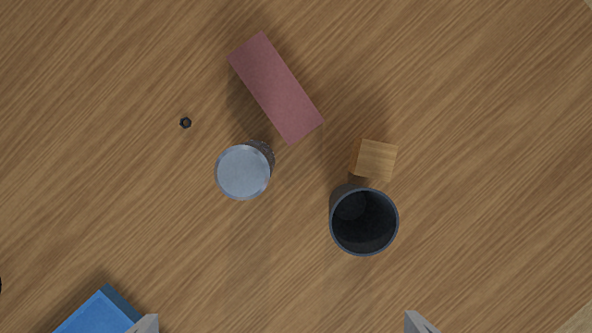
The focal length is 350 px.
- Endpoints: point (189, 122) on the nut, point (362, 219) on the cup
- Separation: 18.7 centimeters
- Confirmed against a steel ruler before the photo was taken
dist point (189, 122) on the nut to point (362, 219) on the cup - 18.7 centimeters
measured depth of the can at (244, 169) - 23.7 centimeters
